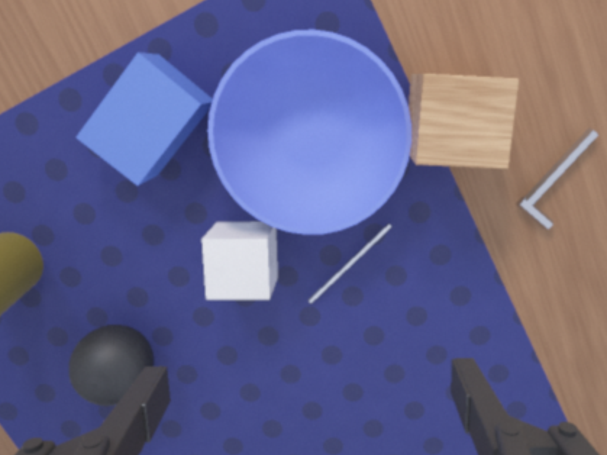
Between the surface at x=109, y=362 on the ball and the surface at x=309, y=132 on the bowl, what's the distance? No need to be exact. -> approximately 21 centimetres
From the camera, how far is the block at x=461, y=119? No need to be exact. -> approximately 31 centimetres
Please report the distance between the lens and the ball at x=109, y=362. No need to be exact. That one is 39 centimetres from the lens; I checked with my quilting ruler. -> 39 centimetres
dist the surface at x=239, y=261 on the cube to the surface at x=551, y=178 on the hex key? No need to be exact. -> approximately 22 centimetres
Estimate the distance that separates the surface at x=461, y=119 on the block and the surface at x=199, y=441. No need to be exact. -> approximately 33 centimetres
